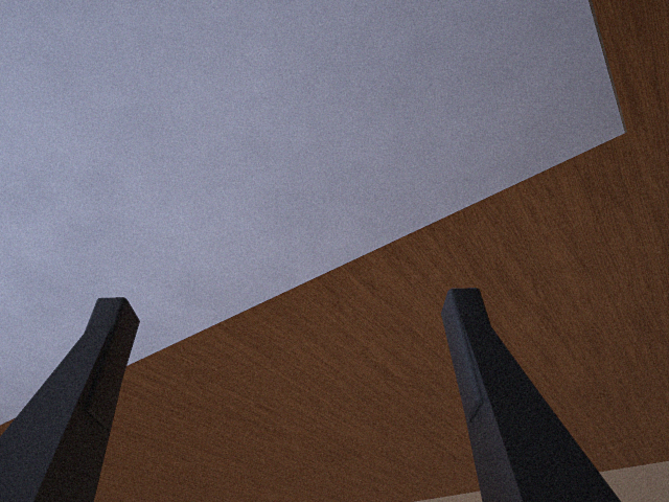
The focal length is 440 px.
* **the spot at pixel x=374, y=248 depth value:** 38 centimetres.
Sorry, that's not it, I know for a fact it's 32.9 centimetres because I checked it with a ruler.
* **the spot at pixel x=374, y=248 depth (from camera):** 32.9 centimetres.
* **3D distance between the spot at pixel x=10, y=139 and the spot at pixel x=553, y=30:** 29.9 centimetres.
